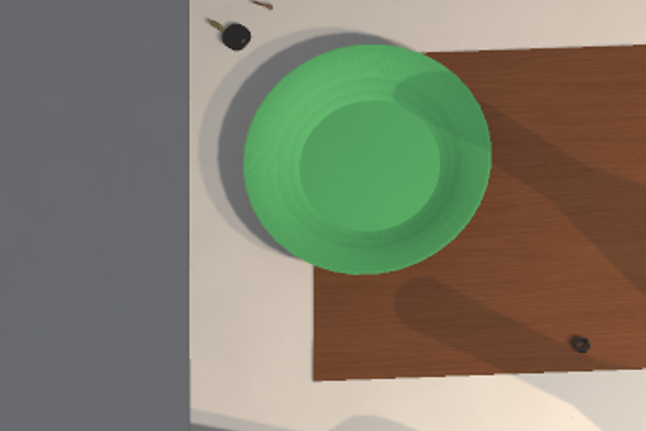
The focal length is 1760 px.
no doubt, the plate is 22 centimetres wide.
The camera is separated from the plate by 159 centimetres.
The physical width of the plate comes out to 22 centimetres.
